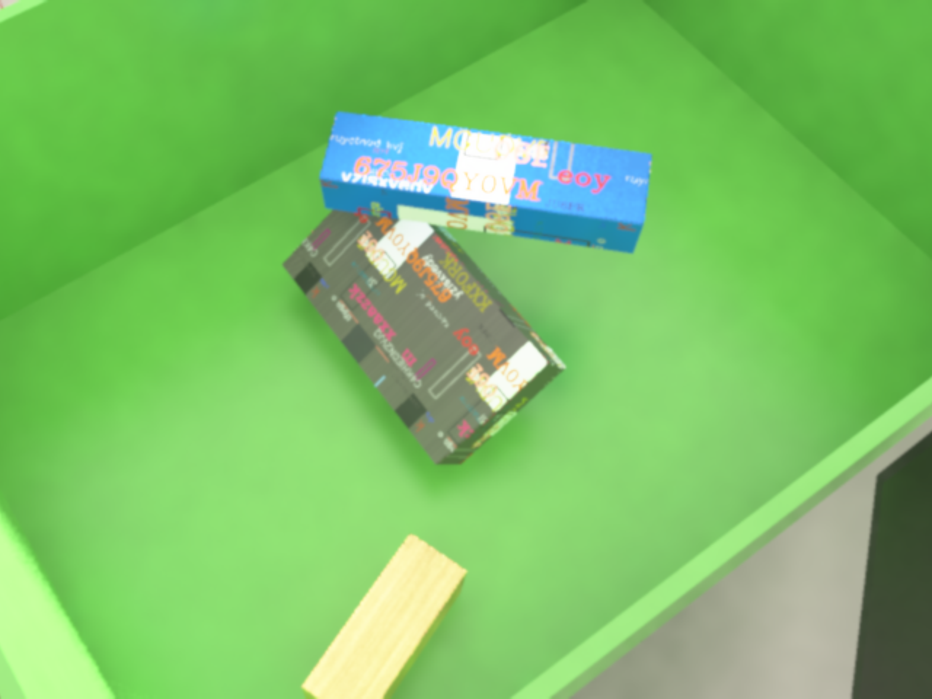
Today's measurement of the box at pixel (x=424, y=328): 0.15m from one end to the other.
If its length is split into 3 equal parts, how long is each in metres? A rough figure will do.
That would be 0.05m.
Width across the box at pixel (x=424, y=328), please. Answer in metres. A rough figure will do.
Measured across, the box at pixel (x=424, y=328) comes to 0.08m.
